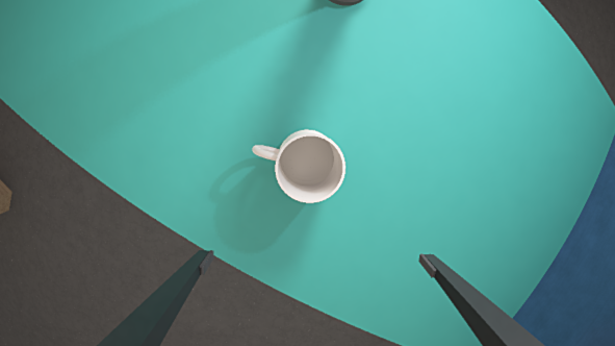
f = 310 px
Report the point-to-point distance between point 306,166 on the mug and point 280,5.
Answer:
25.7 cm
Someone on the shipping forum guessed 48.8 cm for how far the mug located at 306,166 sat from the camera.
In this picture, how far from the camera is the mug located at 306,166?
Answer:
48.1 cm
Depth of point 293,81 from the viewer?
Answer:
45.9 cm
